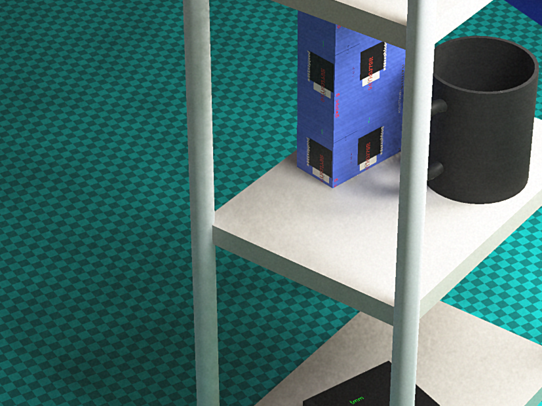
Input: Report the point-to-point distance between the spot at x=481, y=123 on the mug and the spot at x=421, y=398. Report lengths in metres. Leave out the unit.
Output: 0.27
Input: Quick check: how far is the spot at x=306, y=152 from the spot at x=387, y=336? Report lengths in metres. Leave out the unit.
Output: 0.27
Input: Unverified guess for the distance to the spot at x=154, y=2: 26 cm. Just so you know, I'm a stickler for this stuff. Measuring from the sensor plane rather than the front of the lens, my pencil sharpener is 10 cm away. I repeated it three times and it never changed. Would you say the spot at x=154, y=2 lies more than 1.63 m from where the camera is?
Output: Yes.
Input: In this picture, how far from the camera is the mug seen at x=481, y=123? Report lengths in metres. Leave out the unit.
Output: 1.36
